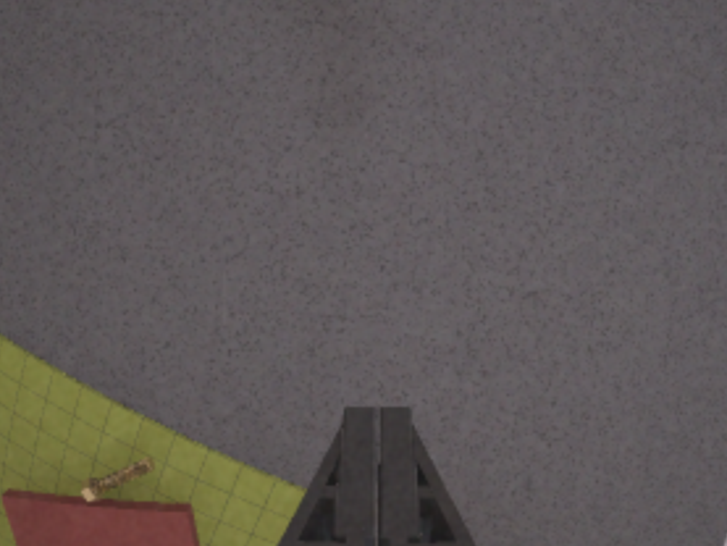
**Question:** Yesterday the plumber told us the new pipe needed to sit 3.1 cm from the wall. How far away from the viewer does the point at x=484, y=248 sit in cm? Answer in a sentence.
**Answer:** The point at x=484, y=248 sits 18.5 cm from the camera.

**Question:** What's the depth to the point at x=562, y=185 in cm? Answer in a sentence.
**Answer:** In camera coordinates, the point at x=562, y=185 has a depth of 18.6 cm.

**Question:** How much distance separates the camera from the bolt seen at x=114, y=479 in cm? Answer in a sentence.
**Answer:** The distance from the camera to the bolt seen at x=114, y=479 is 17.4 cm.

